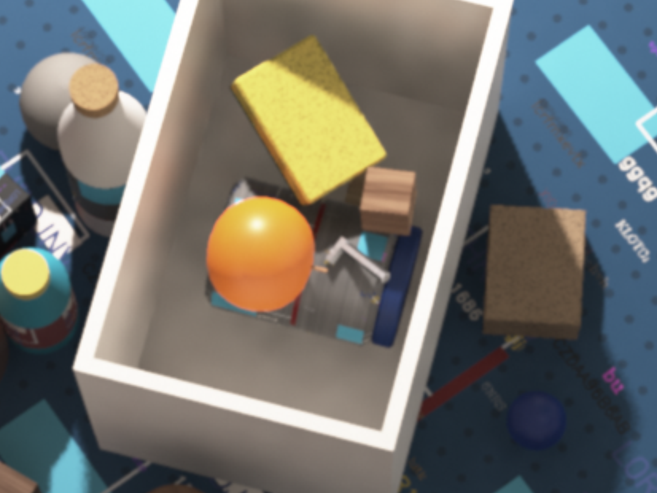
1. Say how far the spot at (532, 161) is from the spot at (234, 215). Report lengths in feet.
around 0.9 feet
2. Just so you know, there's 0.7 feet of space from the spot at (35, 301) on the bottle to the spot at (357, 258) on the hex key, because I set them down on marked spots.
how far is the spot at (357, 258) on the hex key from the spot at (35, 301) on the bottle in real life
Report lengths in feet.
0.7 feet
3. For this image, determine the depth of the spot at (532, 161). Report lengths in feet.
around 7.6 feet
